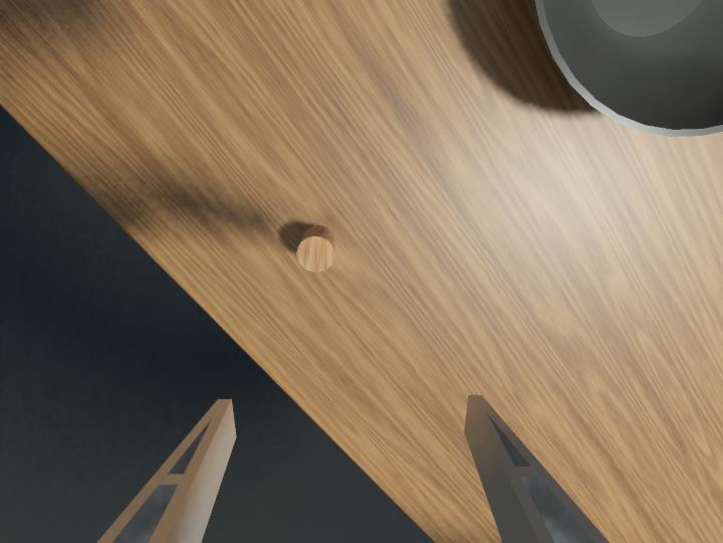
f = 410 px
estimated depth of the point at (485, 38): 0.22 m
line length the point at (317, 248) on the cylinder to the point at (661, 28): 0.21 m
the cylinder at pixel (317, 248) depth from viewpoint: 0.23 m
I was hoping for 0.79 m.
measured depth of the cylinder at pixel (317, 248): 0.23 m
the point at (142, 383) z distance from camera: 0.44 m
